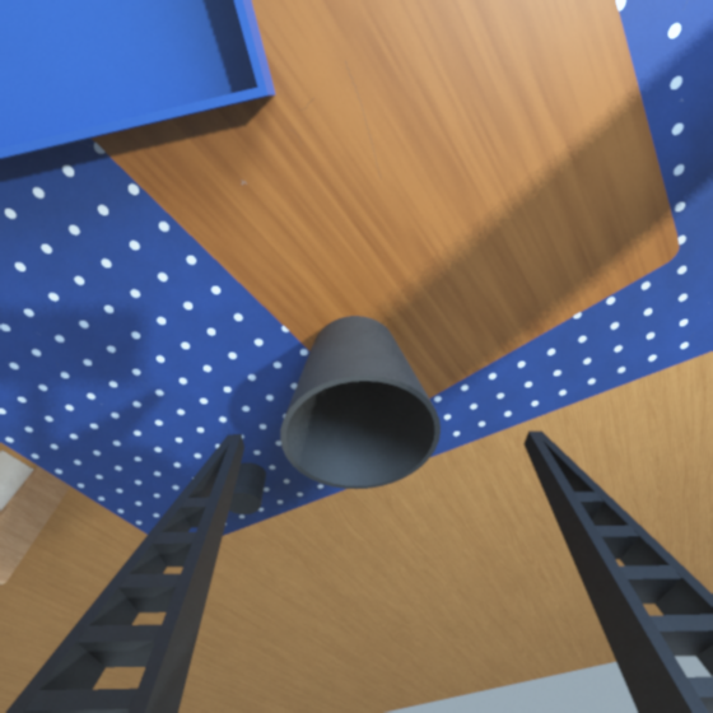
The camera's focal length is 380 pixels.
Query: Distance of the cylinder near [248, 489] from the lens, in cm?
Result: ~31 centimetres
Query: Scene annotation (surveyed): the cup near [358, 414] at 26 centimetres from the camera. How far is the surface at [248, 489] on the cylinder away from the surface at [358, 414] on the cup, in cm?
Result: ~12 centimetres
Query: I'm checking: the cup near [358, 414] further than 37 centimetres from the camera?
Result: no
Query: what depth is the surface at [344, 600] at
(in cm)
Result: ~224 centimetres
